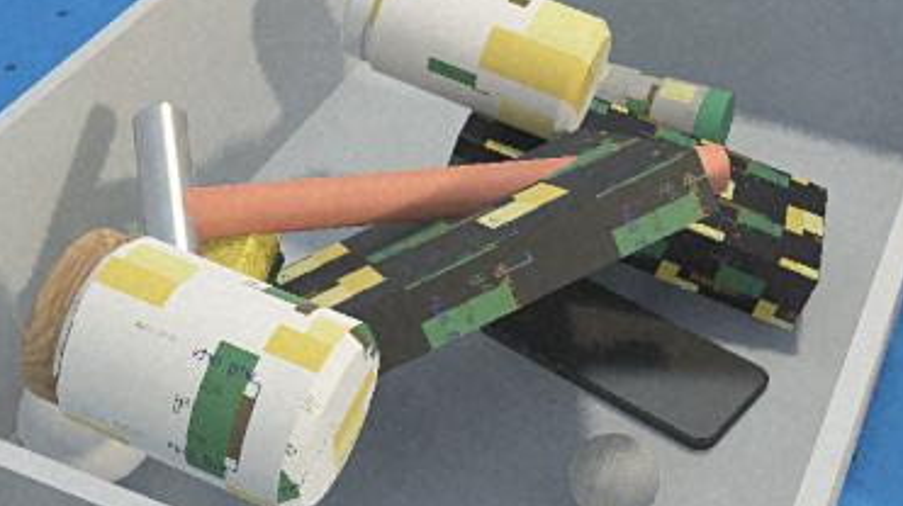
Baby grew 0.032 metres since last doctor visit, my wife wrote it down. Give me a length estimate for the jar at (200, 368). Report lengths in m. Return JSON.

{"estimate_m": 0.133}

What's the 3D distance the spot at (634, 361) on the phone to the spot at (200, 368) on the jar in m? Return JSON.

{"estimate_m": 0.323}

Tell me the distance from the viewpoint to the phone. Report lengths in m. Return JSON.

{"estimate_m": 0.789}

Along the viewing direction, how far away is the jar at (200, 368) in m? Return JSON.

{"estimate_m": 0.536}

